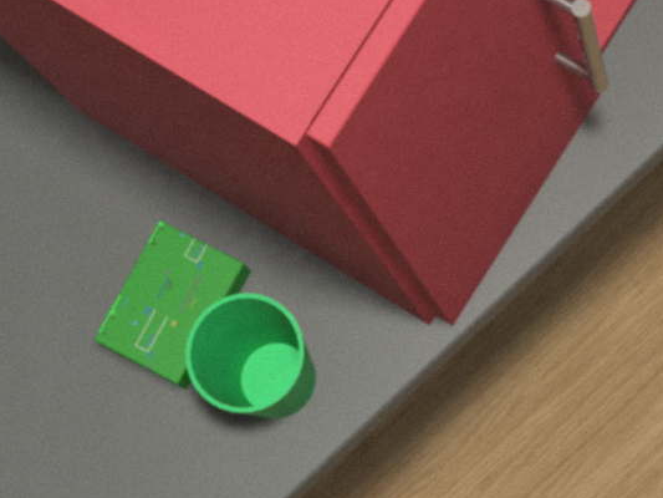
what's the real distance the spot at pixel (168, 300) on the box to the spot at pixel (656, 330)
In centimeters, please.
76 cm
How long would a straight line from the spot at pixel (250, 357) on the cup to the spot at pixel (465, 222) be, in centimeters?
22 cm
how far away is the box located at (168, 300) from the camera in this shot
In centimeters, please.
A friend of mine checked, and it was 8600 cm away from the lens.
It looks closer to 163 cm, so I'd double-check that 8600 cm.
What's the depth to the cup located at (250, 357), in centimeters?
164 cm
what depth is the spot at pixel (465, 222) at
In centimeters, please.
149 cm
